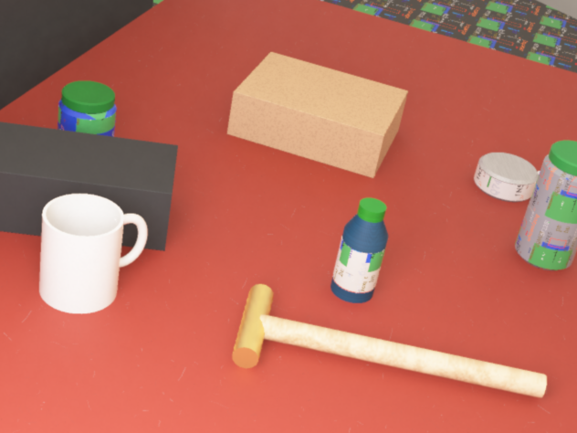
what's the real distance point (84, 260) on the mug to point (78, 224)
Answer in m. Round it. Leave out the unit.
0.08
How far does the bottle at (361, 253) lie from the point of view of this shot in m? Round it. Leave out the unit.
1.11
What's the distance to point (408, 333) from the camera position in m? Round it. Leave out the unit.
1.12
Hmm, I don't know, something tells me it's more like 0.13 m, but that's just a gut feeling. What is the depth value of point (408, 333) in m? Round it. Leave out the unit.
1.12
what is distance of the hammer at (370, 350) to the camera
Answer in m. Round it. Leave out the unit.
1.05
